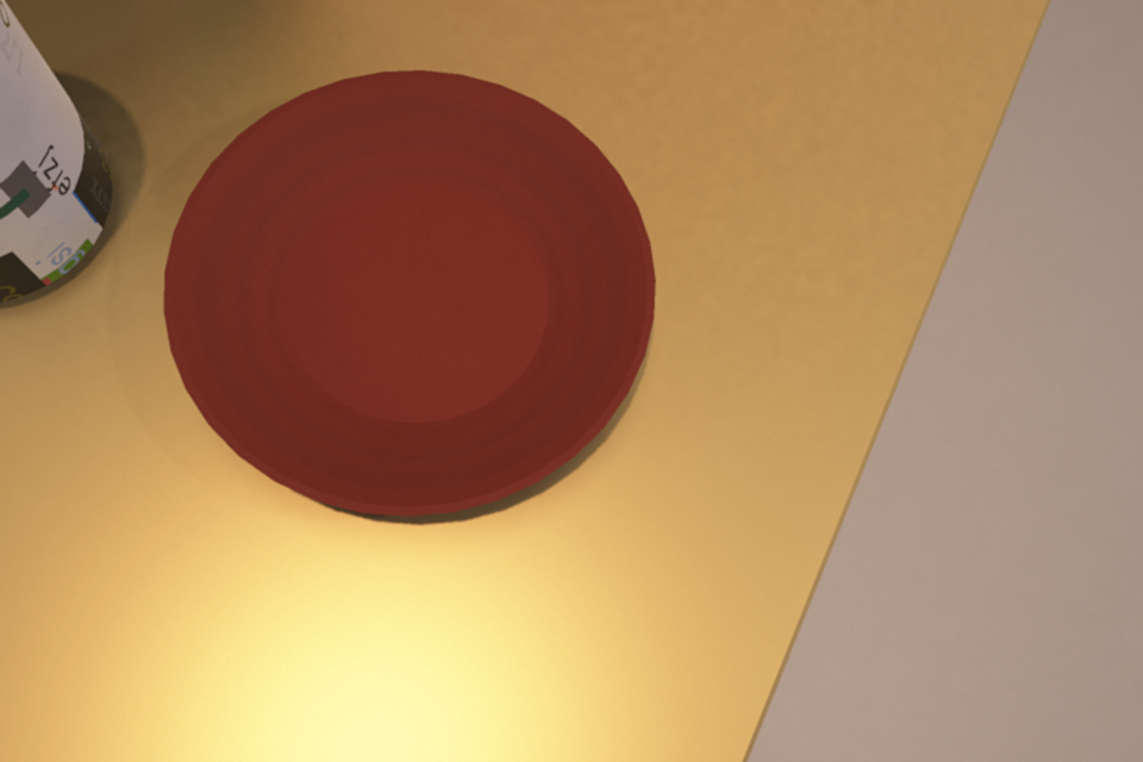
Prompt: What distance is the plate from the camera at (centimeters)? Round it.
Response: 36 centimetres.

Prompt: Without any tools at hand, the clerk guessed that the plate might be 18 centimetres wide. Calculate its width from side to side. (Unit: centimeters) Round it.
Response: 16 centimetres.

